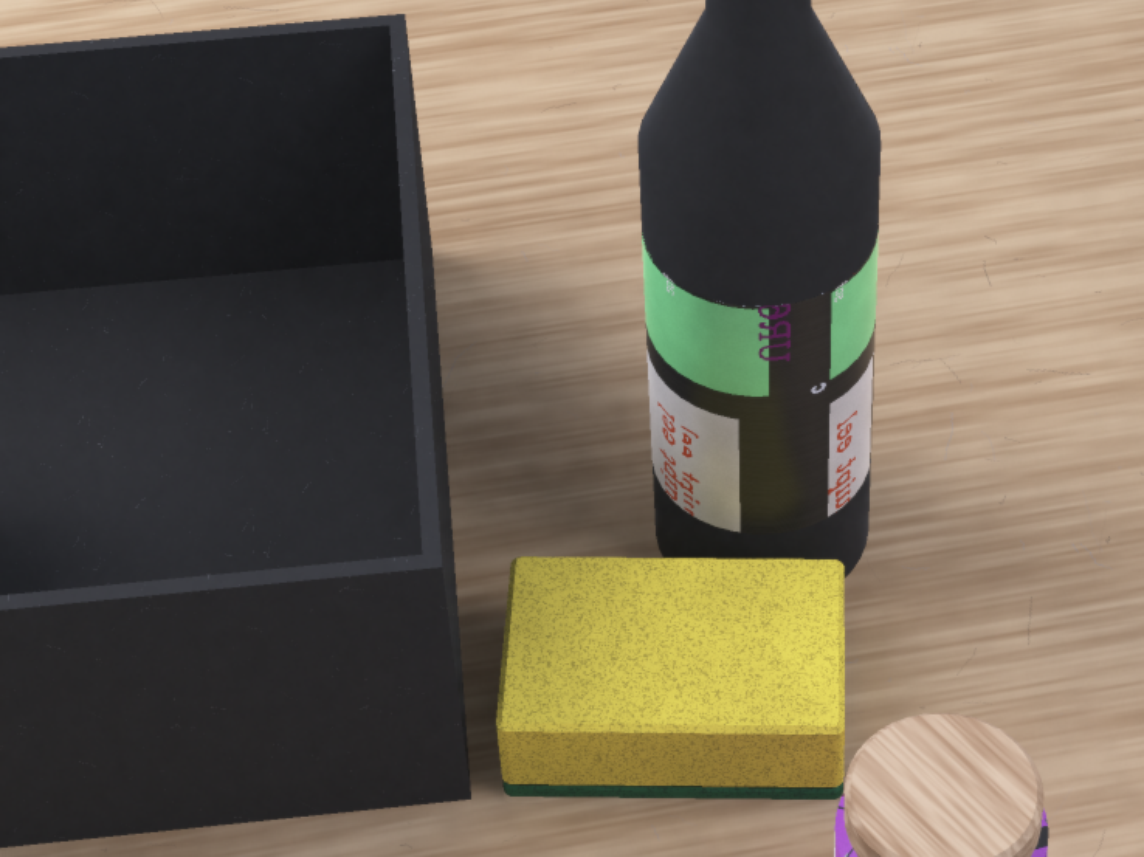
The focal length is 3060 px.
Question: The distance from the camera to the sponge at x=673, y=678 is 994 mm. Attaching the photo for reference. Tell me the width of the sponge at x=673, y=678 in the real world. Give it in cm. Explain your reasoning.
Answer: Depth = 99.4 cm (from the question)
Opposite edges: (501, 676), (844, 679)
Size in the image = √((844 - 501)² + (679 - 676)²) = 343 px
Actual size = depth · size in the image / focal length = 99.4 · 343 / 3060 = 11.1 cm
